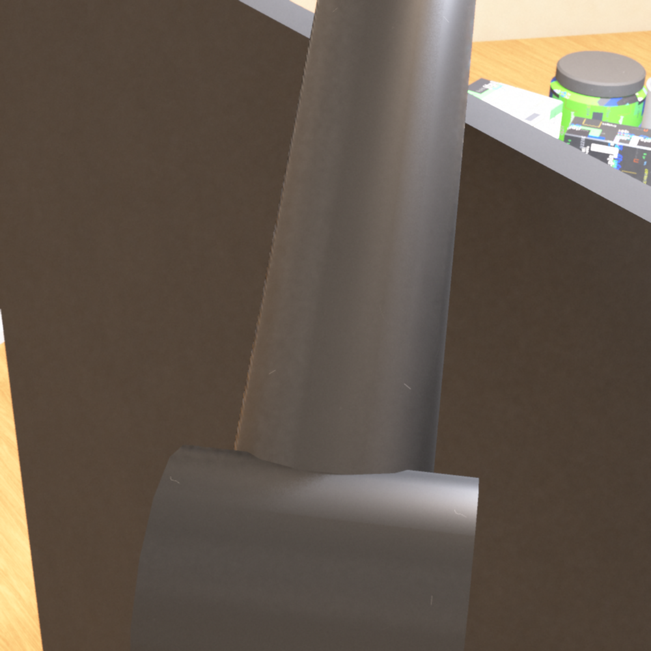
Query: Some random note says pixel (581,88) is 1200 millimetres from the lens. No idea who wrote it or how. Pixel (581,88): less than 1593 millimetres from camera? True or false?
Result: true
